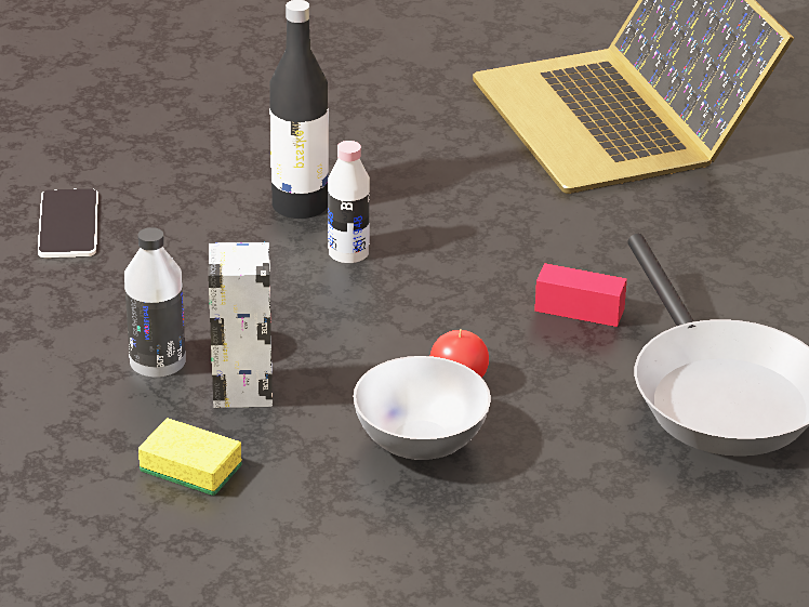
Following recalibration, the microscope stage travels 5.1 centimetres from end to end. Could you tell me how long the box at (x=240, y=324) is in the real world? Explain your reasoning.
Distance ≈ 285.6 cm
Endpoints: (238, 243), (242, 406)
Span in the image = √((242 − 238)² + (406 − 243)²) = 163 px
Focal length ≈ 2410 px
Physical span = distance × span in the image / focal length = 285.6 × 163 / 2410 = 19.3 cm
